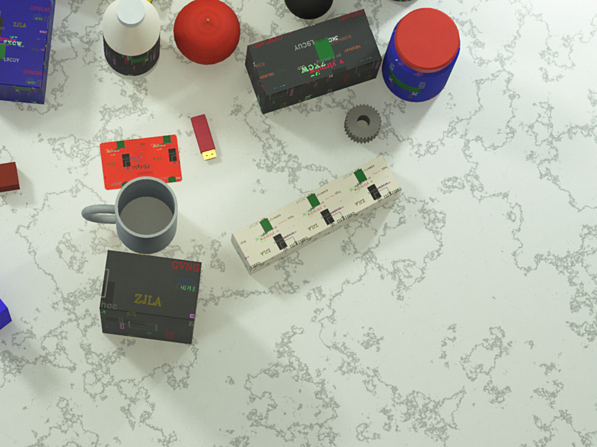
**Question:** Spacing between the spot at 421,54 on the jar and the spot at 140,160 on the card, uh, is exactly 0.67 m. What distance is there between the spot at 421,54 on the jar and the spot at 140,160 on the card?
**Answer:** 0.67 m

